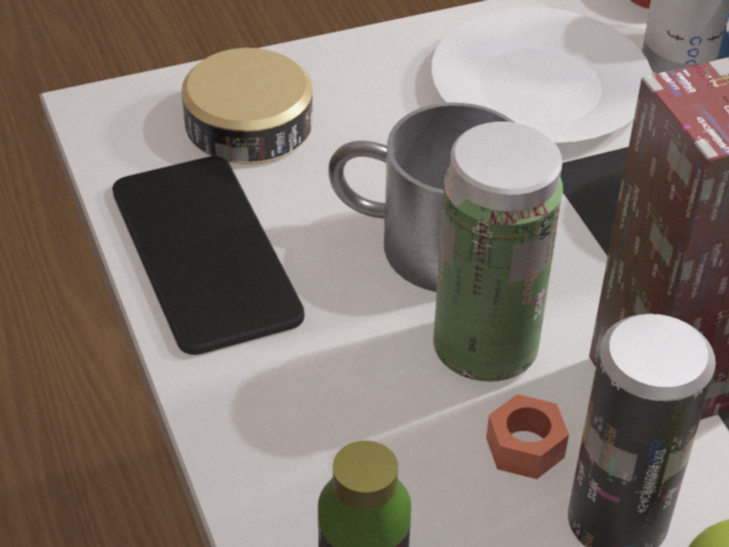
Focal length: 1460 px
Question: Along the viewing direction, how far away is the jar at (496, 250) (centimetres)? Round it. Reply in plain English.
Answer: Estimated at 75 centimetres.

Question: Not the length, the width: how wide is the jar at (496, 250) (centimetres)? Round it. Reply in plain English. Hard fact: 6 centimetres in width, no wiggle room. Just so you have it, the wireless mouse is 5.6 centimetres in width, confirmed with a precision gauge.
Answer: 6 centimetres wide.

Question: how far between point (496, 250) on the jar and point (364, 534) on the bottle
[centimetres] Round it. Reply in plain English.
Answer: I get 17 centimetres.

